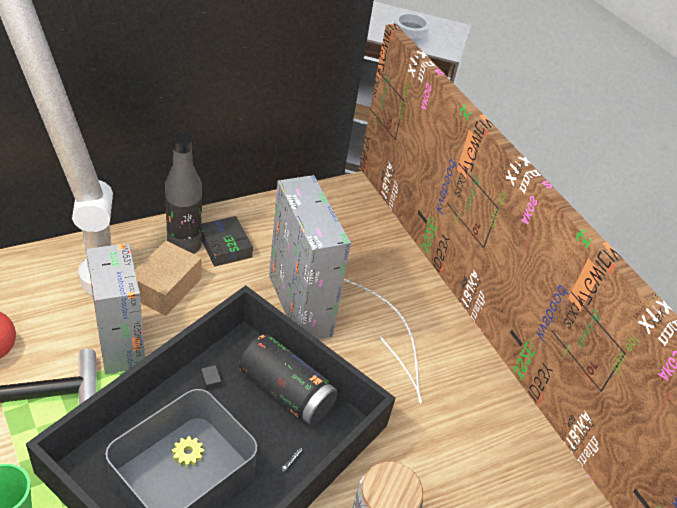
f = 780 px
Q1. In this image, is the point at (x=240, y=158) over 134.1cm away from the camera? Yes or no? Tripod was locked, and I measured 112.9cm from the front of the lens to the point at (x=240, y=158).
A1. no

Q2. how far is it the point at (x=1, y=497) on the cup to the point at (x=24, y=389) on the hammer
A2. Straight line: 12.6cm.

